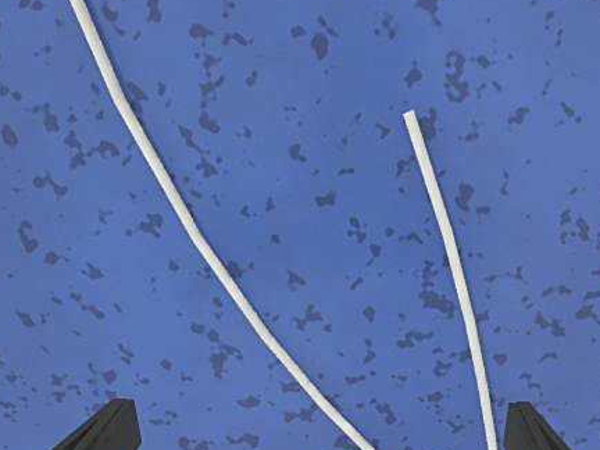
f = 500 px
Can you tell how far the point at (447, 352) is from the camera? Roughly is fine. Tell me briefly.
It's about 18 cm away.
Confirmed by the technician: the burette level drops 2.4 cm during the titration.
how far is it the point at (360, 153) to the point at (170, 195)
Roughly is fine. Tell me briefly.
roughly 6 cm
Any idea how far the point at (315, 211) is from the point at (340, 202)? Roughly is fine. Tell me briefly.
They're about 1 cm apart.
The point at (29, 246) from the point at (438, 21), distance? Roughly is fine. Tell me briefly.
approx 16 cm
